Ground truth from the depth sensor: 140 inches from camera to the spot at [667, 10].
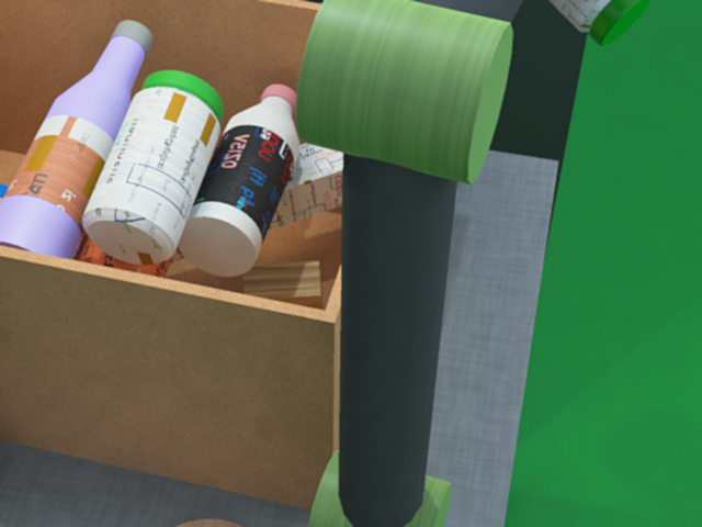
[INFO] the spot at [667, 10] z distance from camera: 140 inches.
